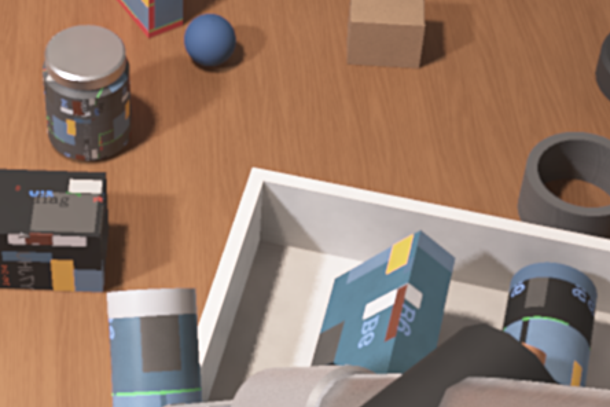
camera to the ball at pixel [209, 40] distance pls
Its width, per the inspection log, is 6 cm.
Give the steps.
True size: about 6.0 cm (given)
Edge pixels: (184, 39), (235, 39)
Size in pixels = 235 - 184 = 51 px
Focal length: about 1650 px
Distance from the camera = focal length * true size / size in pixels = 1650 * 6.0 / 51 = 194.1 cm
